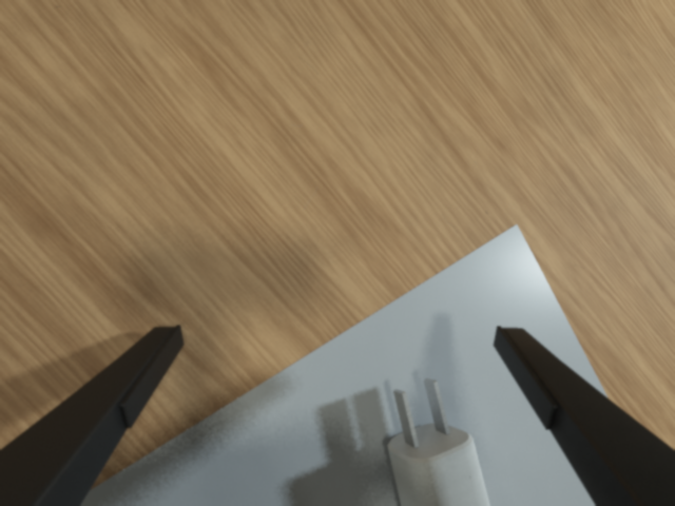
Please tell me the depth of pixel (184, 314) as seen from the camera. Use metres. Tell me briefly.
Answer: The camera sees pixel (184, 314) at a depth of 0.121 m.
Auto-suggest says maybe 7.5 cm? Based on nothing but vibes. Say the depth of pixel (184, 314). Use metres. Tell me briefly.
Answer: The range from the camera to pixel (184, 314) is 0.121 m.
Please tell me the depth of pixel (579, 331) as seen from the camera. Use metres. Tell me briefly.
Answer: The depth of pixel (579, 331) is 0.179 m.
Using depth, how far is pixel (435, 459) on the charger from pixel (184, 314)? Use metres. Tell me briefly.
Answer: Measured point to point, pixel (435, 459) on the charger and pixel (184, 314) are 0.09 m apart.
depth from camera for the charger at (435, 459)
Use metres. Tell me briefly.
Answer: Seen from the camera, the charger at (435, 459) lies at a depth of 0.114 m.
